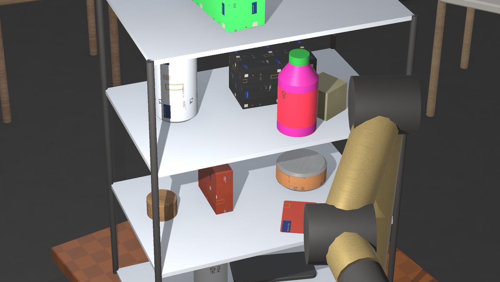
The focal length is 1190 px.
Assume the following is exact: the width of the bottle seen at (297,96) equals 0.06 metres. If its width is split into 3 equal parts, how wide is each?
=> That comes to 0.02 metres.
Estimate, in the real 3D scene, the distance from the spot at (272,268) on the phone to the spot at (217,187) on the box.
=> The distance from the spot at (272,268) on the phone to the spot at (217,187) on the box is 0.26 metres.
